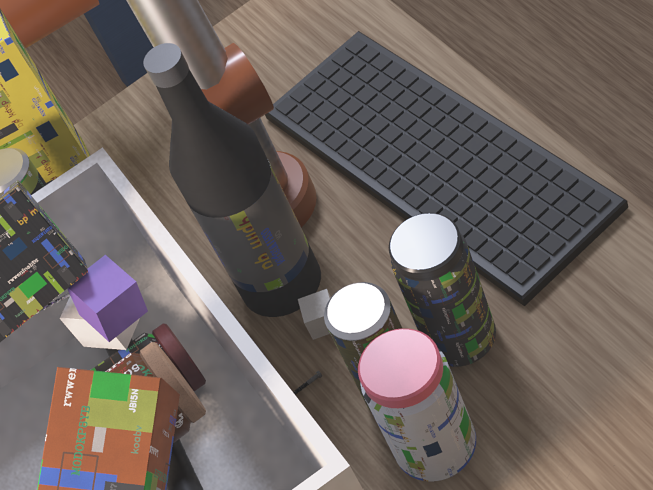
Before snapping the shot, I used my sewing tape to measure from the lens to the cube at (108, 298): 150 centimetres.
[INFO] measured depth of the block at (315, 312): 162 centimetres.
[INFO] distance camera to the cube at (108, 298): 150 centimetres.
